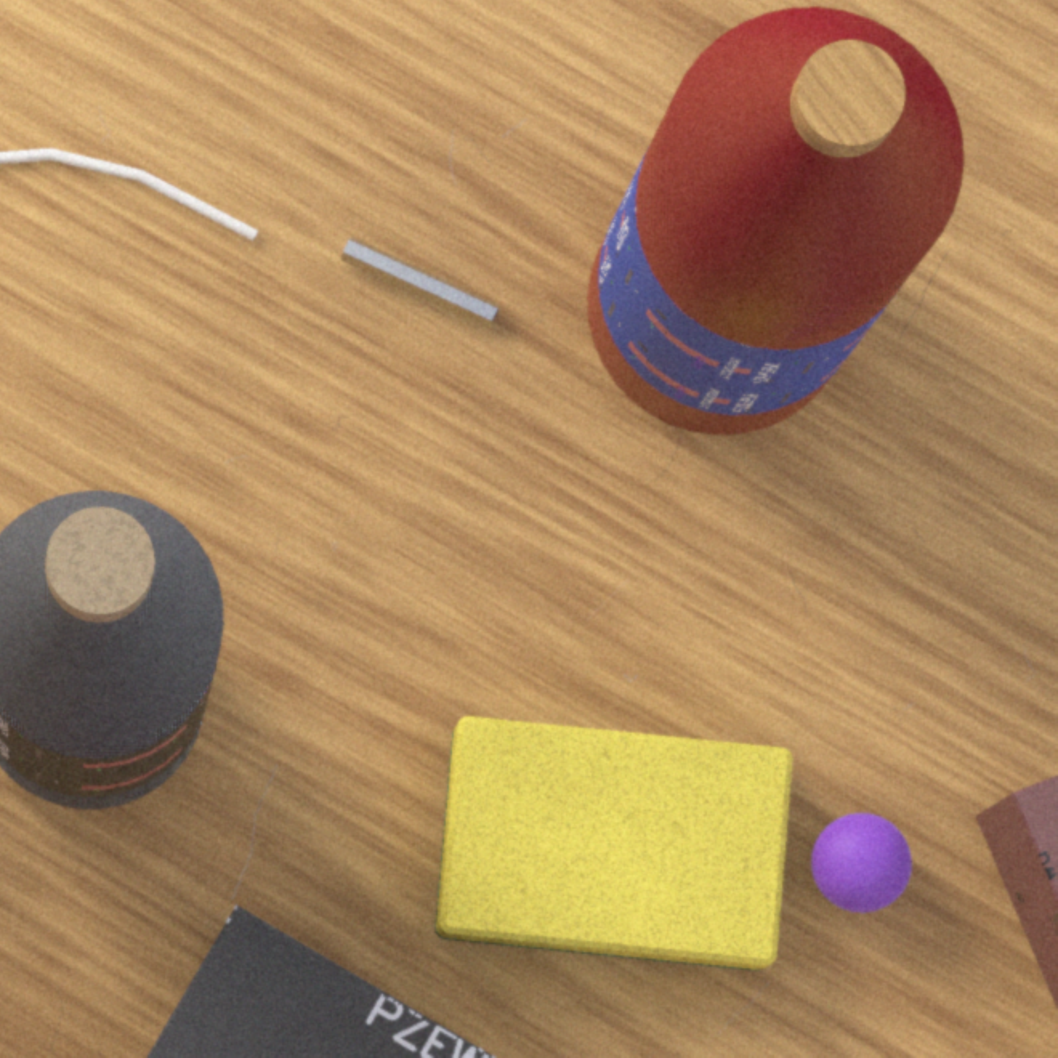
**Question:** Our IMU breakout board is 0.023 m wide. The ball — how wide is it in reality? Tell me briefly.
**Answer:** About 0.03 m across.

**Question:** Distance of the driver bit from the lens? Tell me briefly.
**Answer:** Around 1.9 m.

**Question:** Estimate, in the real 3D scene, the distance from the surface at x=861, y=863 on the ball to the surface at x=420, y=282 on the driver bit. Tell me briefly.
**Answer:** roughly 0.24 m

